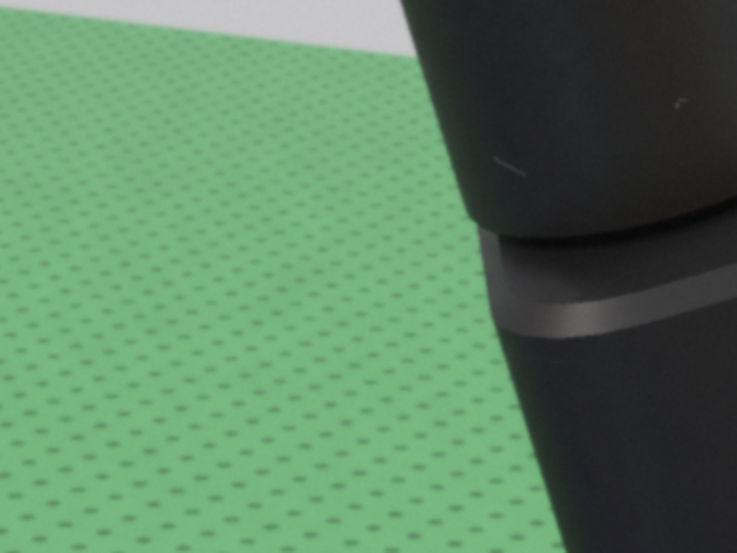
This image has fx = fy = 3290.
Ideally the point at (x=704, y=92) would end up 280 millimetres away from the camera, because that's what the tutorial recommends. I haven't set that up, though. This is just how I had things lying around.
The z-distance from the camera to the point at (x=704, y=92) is 457 millimetres.
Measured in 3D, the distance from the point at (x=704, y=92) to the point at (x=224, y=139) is 4306 millimetres.
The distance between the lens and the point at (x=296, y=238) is 4243 millimetres.
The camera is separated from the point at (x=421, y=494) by 3320 millimetres.
